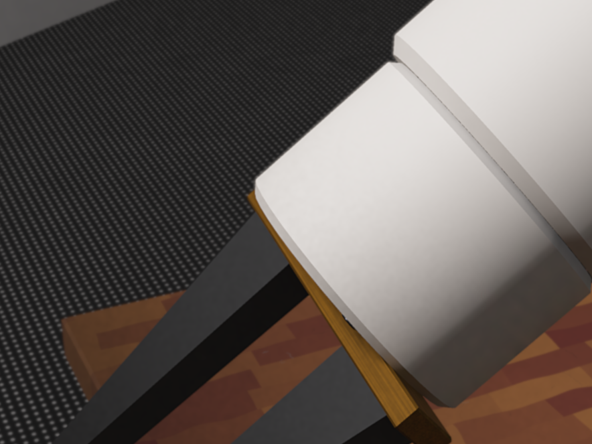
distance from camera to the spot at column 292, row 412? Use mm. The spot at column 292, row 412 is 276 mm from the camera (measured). 276 mm
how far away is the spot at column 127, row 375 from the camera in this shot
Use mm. about 315 mm
